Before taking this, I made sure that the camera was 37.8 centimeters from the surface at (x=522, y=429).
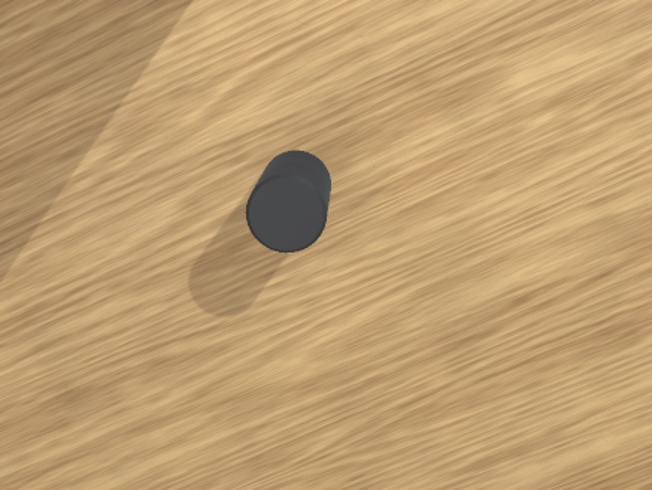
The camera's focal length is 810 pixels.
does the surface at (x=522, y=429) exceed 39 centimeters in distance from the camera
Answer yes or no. No.
